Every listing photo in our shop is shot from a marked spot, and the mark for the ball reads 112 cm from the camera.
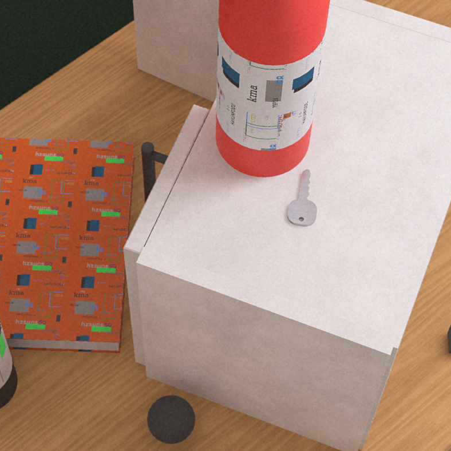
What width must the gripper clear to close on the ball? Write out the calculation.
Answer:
Distance from the camera = 112.0 cm (given)
Endpoints: (154, 436), (188, 402)
Apparent size = √((188 − 154)² + (436 − 402)²) = 48 px
Focal length ≈ 1280 px
True size = distance from the camera × apparent size ÷ focal length = 112.0 × 48 ÷ 1280 = 4.2 cm
